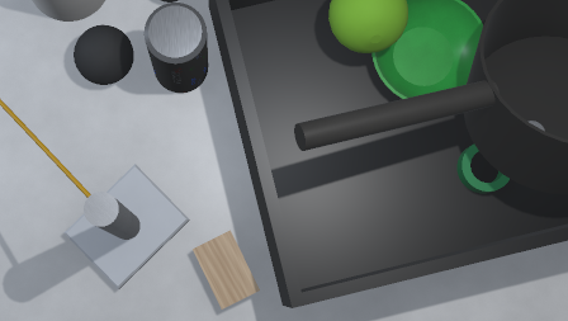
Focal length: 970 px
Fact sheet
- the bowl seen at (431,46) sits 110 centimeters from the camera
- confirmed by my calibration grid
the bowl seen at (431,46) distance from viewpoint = 110 centimeters.
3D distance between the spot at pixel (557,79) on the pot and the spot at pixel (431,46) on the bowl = 14.1 centimeters.
